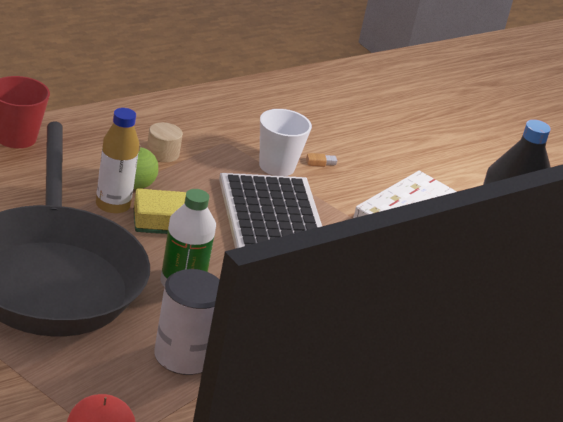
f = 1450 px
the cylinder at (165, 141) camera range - 211 cm
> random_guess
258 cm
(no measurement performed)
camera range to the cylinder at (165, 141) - 211 cm
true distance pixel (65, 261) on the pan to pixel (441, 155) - 69 cm
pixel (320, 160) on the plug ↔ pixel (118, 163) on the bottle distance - 36 cm
